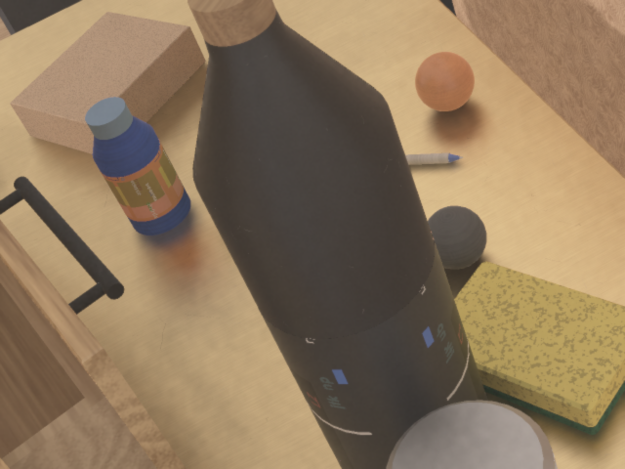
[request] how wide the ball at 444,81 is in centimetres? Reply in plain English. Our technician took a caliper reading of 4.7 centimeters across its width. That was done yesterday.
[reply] The ball at 444,81 has a width of 4.7 centimeters.
